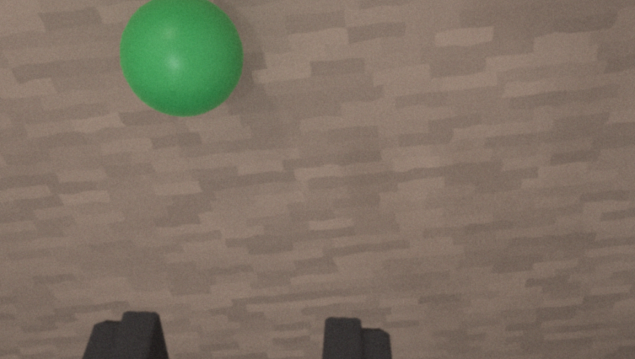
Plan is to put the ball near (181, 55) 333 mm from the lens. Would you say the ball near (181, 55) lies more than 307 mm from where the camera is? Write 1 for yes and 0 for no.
0
